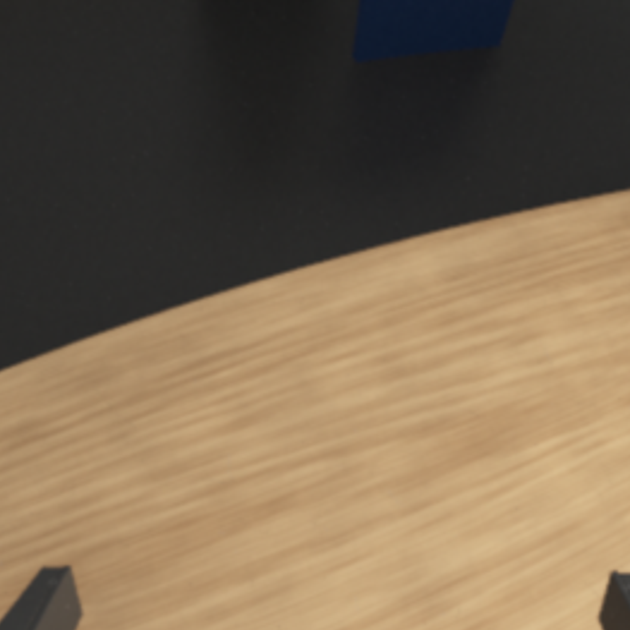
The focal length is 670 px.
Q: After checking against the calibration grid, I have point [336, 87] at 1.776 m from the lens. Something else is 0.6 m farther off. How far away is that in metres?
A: Going by the figure you gave, it's 2.376 m.
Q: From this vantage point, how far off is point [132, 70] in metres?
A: That's 1.801 m.
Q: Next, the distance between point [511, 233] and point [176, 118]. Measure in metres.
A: It comes to 1.342 m.
